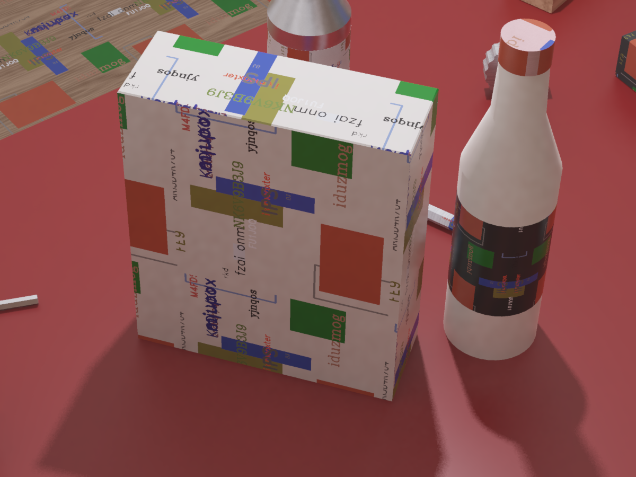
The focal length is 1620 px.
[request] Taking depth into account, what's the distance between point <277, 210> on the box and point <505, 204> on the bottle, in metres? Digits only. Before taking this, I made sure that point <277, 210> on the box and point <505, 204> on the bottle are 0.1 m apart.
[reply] 0.1
